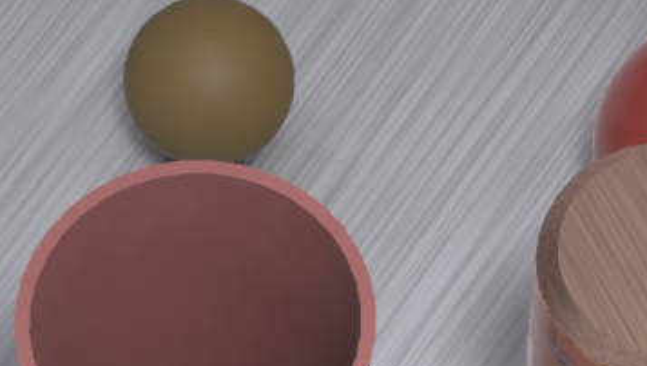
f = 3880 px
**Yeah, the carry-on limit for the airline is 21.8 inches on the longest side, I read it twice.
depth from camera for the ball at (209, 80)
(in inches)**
Approximately 34.7 inches.

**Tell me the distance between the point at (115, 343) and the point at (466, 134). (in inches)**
Approximately 5.1 inches.

